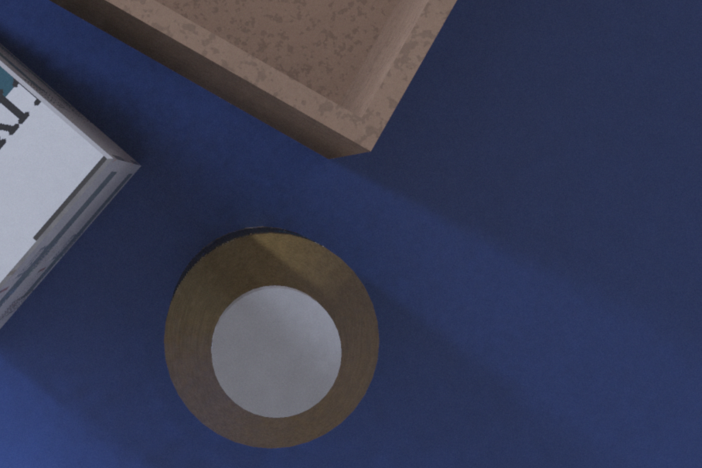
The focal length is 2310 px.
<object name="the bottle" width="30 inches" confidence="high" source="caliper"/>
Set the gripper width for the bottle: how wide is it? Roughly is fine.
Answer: It looks closer to 2 inches, so I'd double-check that 30 inches.
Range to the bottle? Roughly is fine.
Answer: ~21 inches
